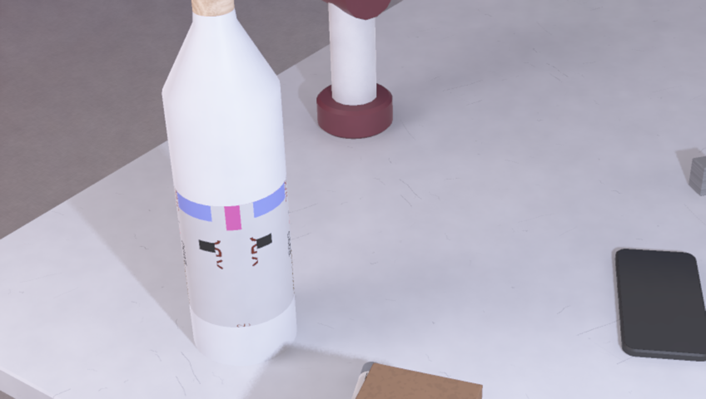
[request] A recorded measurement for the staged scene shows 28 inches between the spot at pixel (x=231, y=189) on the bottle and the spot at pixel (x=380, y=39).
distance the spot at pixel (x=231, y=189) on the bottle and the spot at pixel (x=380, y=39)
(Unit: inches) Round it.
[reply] 28 inches
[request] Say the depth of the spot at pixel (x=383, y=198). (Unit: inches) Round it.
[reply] 47 inches
